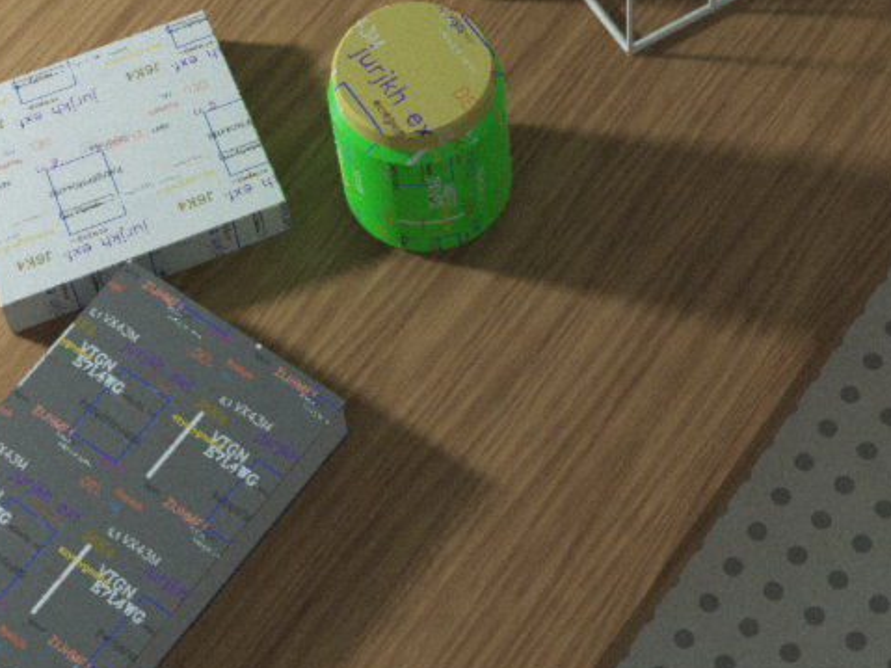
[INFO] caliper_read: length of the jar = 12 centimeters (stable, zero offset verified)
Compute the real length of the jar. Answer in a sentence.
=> The overall length of the jar works out to 12 centimeters.
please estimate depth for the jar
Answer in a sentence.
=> Along the camera's viewing axis, the jar is 112.1 centimeters out.
